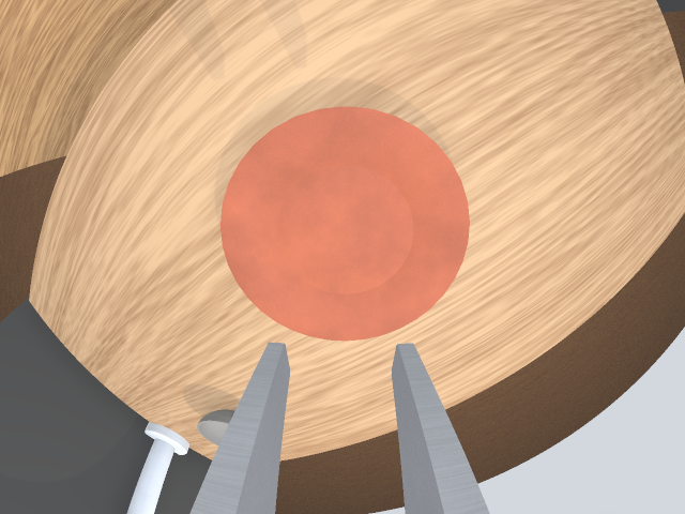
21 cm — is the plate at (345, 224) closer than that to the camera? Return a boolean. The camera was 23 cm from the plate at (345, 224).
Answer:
false
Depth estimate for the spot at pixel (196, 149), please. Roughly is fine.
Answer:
20 cm
